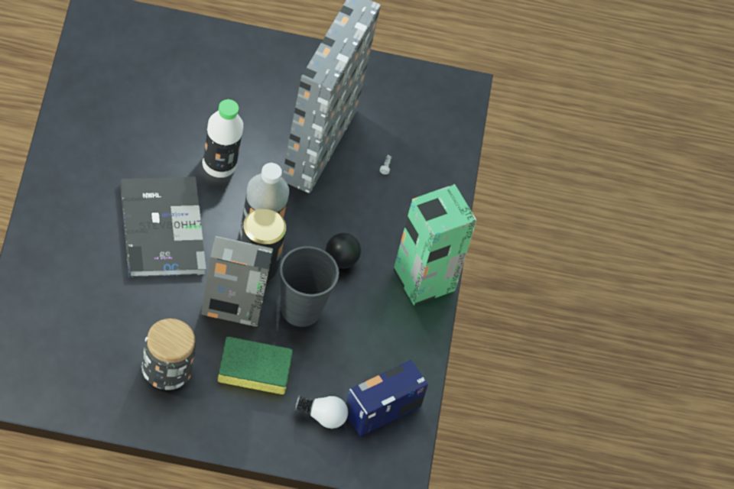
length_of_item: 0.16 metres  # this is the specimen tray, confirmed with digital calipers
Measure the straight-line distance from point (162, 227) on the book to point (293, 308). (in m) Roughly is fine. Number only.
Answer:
0.3
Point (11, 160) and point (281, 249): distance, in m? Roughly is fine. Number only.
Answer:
1.2
